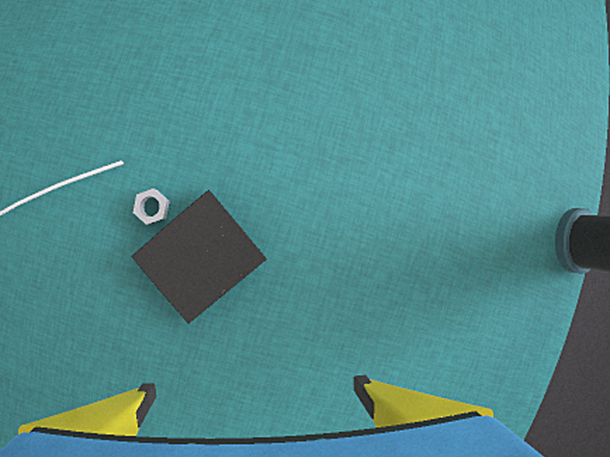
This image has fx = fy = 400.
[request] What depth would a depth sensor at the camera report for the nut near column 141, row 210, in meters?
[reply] 0.377
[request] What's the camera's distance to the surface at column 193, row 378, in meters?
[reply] 0.402
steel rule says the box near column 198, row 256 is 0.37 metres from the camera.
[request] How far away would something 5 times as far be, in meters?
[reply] 1.85
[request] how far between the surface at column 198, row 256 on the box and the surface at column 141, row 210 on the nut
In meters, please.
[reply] 0.077
